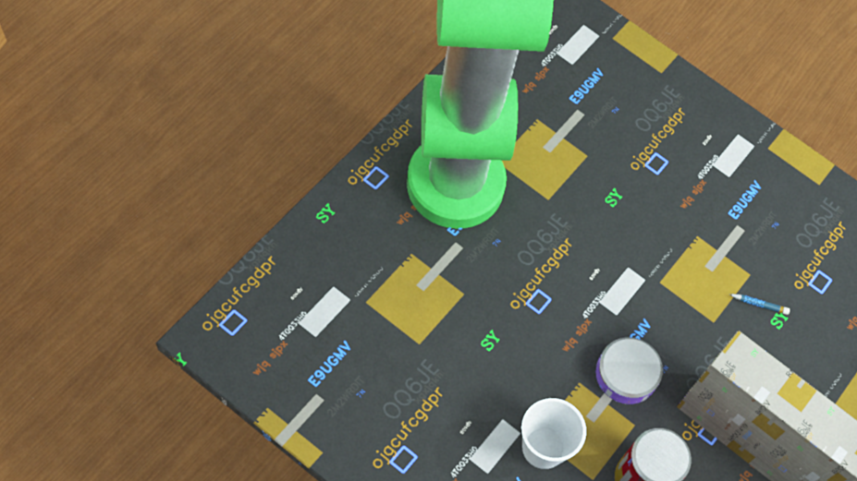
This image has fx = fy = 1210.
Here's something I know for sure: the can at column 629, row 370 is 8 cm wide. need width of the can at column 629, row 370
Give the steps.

Real size = 8.0 cm, as given
Answer: 8.0 cm
